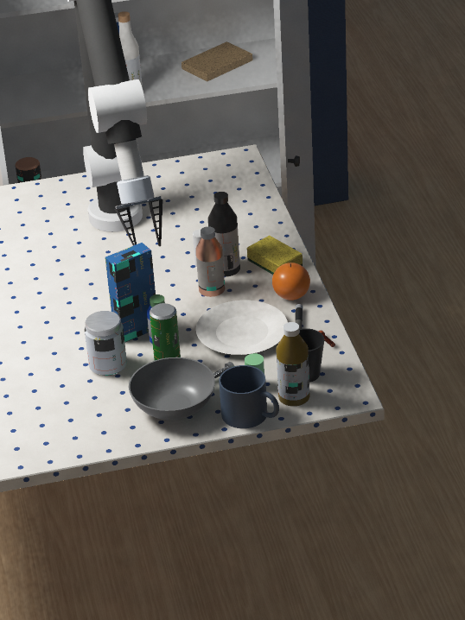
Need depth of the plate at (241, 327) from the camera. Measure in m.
3.59
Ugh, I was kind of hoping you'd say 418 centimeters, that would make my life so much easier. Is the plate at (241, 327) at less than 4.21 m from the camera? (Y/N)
Y
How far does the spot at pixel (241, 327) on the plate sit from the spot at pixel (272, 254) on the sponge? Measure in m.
0.23
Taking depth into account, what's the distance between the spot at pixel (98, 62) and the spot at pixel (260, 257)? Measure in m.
0.56
